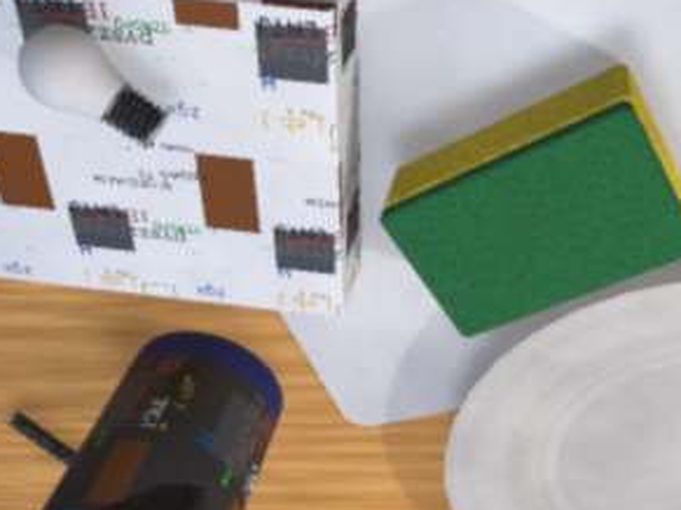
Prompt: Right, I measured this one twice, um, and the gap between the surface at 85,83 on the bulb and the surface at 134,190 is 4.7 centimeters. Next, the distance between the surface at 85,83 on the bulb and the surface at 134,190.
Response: 4.7 centimeters

